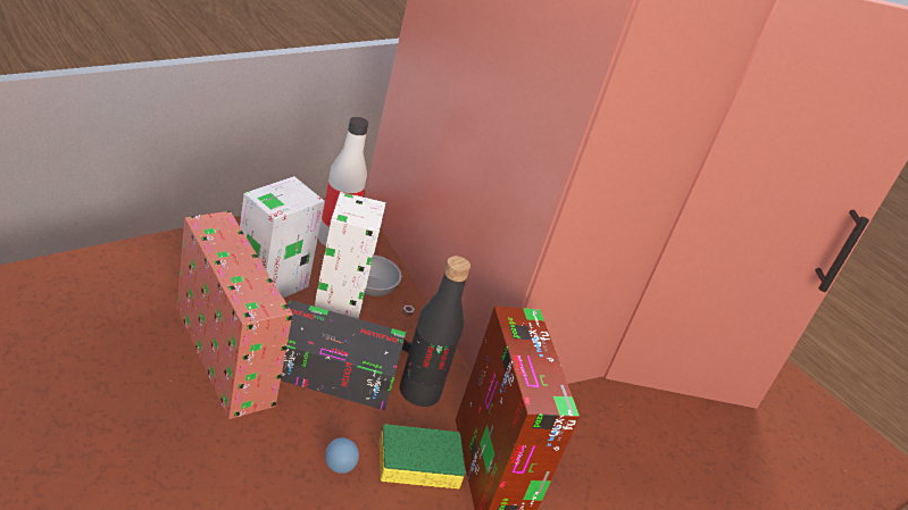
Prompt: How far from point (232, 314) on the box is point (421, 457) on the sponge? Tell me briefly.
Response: About 297 mm.

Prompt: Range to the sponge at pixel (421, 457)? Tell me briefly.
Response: Roughly 1098 mm.

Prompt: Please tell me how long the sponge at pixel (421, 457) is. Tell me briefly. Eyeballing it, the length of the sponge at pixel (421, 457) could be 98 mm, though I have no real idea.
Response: I'd say 107 mm.

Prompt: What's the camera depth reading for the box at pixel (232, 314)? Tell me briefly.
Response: Approximately 1066 mm.

